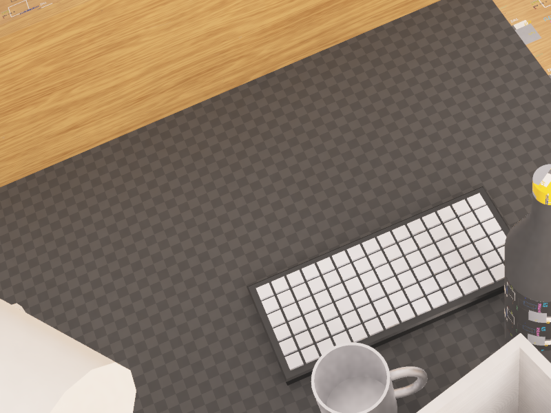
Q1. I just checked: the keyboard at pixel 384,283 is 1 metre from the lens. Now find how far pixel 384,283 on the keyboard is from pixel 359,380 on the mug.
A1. 0.101 metres

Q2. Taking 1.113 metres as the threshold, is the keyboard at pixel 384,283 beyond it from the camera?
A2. no

